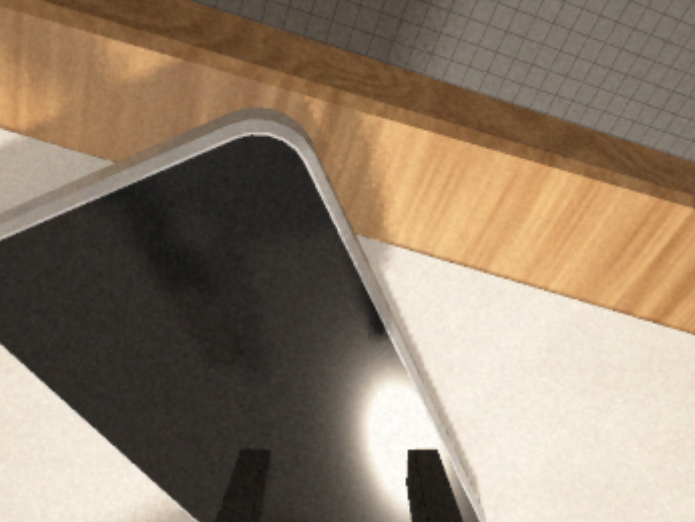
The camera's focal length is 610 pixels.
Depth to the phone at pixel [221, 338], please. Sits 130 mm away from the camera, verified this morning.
130 mm
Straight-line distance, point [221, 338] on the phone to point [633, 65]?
818 mm
